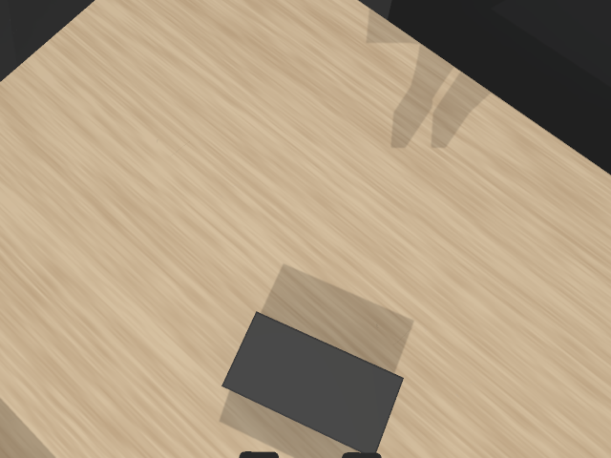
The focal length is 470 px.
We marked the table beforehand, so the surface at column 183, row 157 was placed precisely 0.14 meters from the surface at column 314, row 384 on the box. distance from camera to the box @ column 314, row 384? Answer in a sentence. That's 0.198 meters.
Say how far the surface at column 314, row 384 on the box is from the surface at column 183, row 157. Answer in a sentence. It comes to 0.14 meters.
